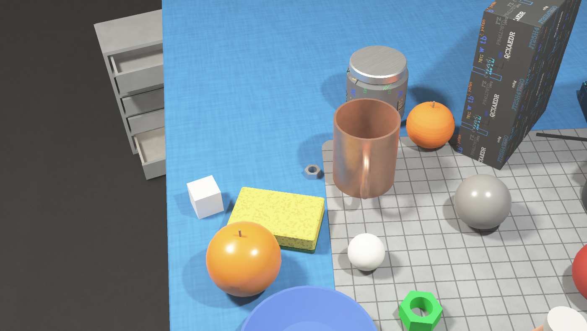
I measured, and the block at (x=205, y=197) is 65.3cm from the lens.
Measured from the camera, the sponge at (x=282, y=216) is 63.5cm away.
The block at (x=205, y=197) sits 65.3cm from the camera.
